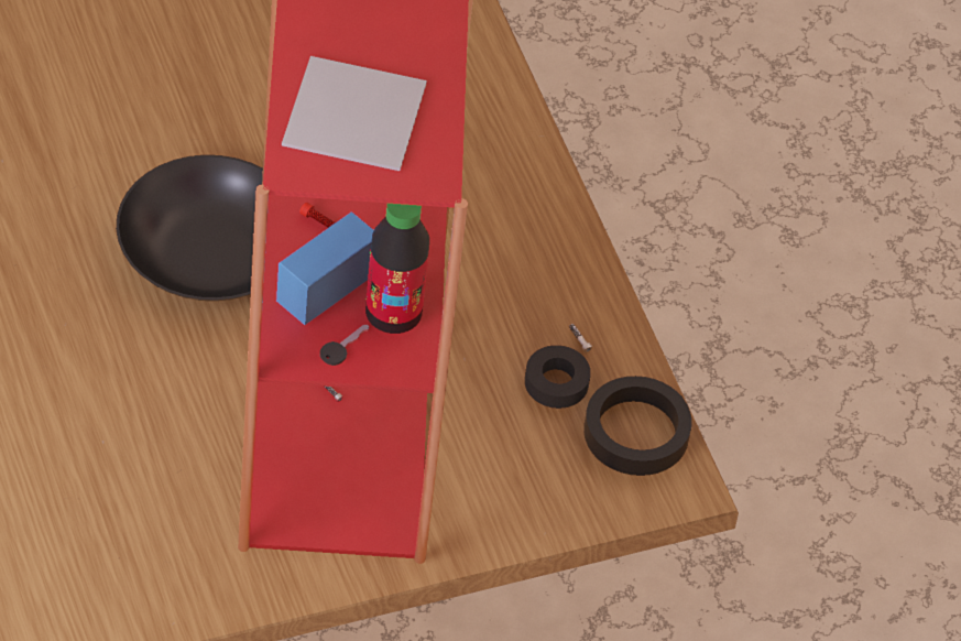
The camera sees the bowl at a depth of 13 ft.
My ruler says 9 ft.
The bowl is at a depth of 9 ft.
